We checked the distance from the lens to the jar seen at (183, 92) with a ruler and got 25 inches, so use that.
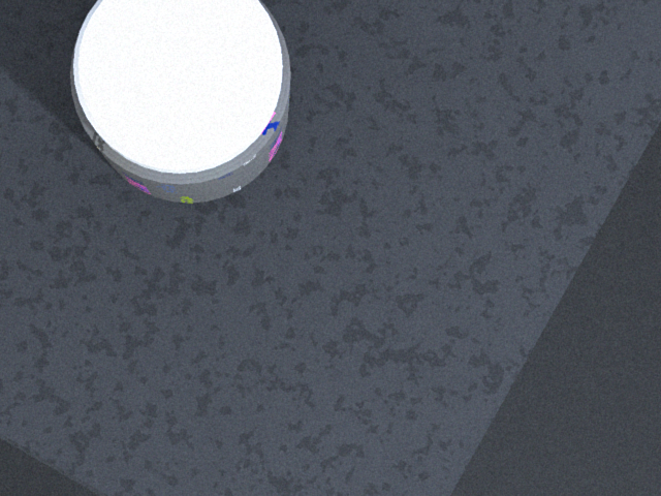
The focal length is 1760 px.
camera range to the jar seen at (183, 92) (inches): 25
